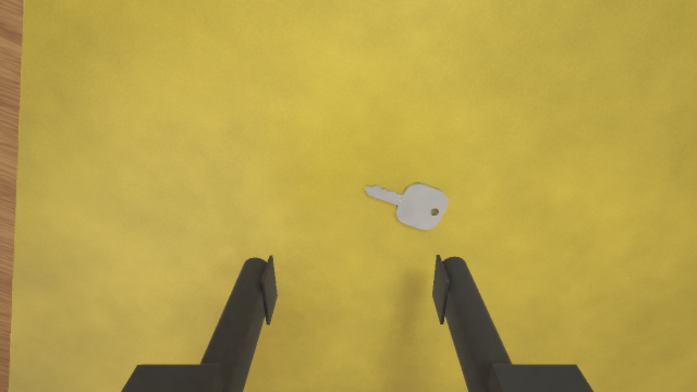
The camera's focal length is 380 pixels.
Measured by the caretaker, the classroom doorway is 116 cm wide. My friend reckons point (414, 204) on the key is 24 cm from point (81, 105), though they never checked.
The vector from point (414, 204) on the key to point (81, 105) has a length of 16 cm.
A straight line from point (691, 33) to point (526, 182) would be 8 cm long.
